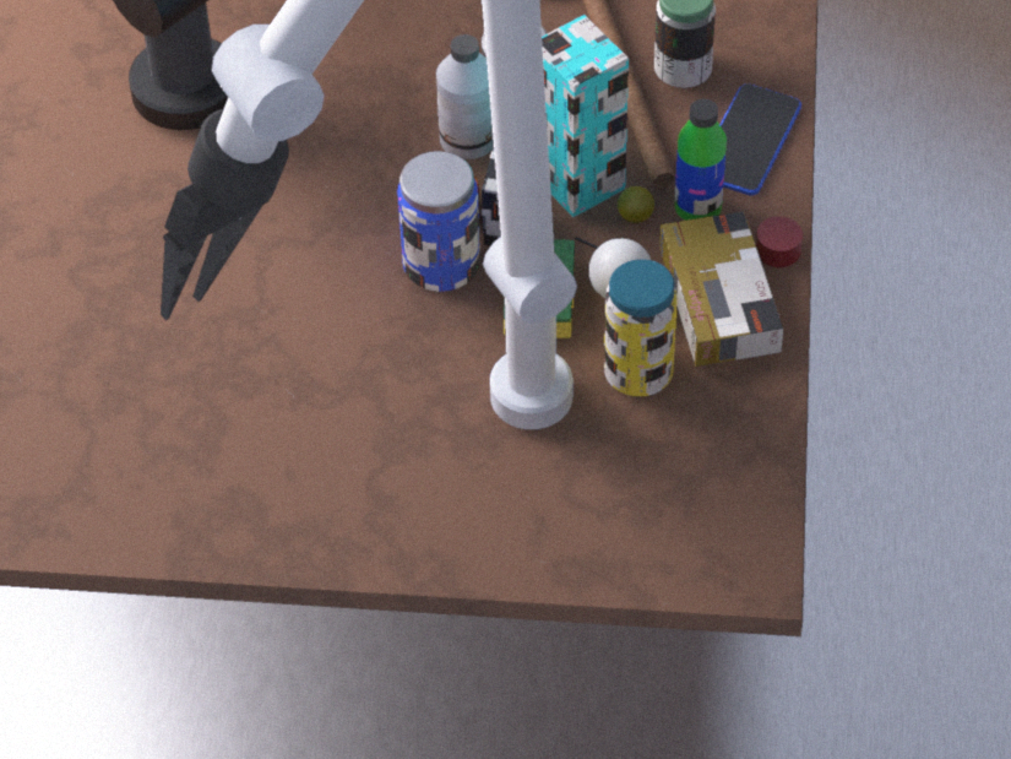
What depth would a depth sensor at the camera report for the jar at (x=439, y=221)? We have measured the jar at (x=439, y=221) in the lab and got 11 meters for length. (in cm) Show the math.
11 meters can't be right, so I'll go by the picture.
Physical size: about 15.0 cm
Opposite edges: (436, 152), (441, 289)
Size in pixels = sqrt((441 - 436)^2 + (289 - 152)^2) = 137 px
Focal length: about 2690 px
Depth = focal length * physical size / size in pixels = 2690 * 15.0 / 137 = 294.5 cm
